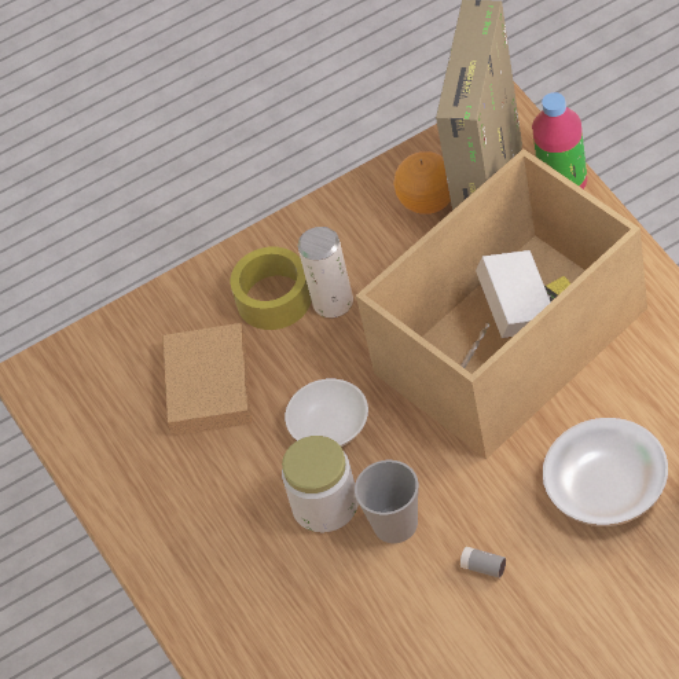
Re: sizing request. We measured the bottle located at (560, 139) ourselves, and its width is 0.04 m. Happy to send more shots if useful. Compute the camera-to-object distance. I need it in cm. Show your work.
Actual span = 4.0 cm, as given
Opposite edges: (535, 144), (582, 139)
Span in the image = √((582 - 535)² + (144 - 139)²) = 47 px
Focal length ≈ 2680 px
Depth = focal length · actual span / span in the image = 2680 · 4.0 / 47 = 228.1 cm
